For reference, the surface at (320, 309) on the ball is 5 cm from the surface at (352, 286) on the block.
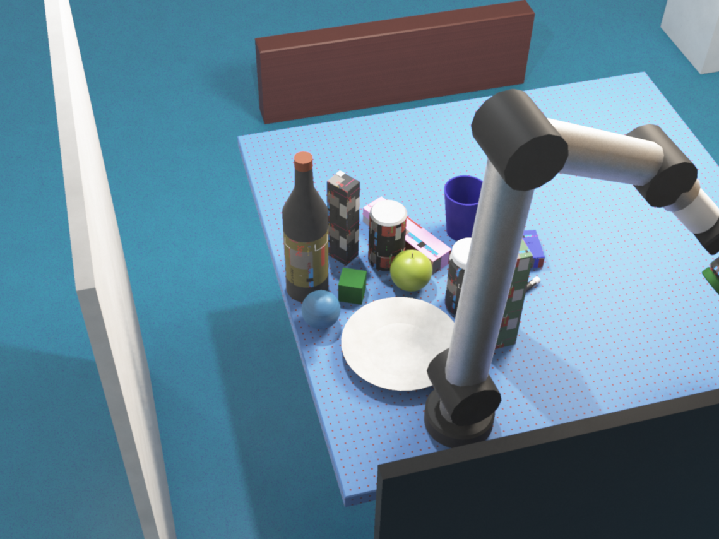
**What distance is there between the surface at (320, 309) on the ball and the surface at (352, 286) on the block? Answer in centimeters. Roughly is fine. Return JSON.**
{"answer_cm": 5}

